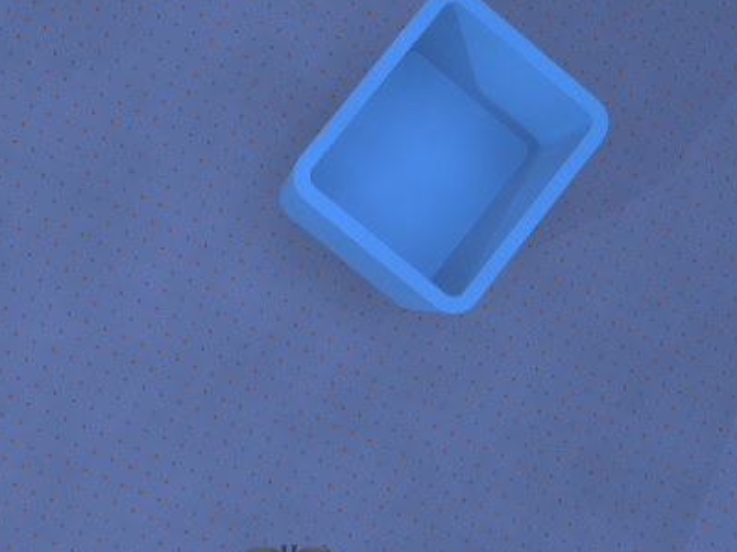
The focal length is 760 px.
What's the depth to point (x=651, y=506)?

47.2 centimetres.

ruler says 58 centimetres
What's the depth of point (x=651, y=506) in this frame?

58 centimetres.

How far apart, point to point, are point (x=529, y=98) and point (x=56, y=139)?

31.5 centimetres.

